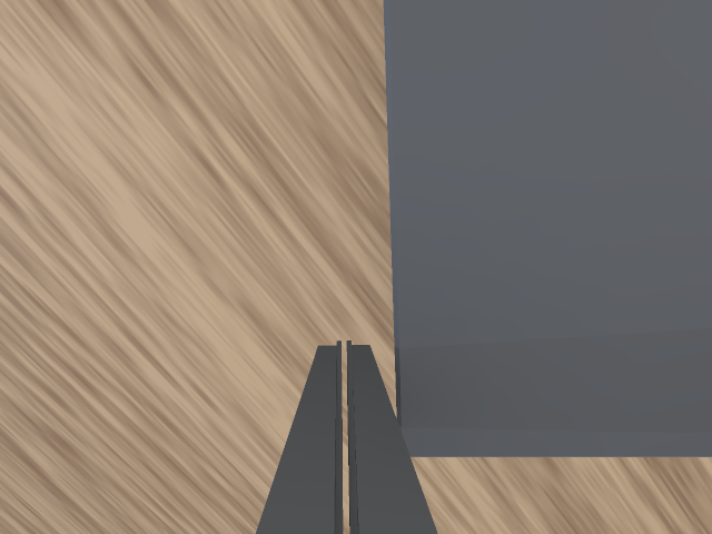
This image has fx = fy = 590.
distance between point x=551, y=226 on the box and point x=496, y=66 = 0.024 m
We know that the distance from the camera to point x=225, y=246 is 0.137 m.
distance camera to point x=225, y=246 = 0.137 m
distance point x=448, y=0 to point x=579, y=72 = 0.019 m
